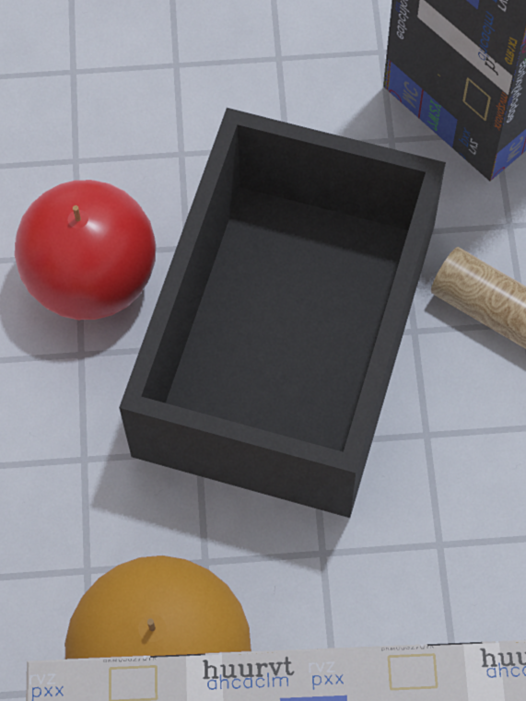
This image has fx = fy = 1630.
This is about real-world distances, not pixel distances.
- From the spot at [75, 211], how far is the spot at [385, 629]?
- About 23 cm
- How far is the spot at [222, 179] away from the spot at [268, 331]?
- About 8 cm
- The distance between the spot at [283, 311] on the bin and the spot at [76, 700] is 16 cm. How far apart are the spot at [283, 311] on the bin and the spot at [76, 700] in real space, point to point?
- 16 cm
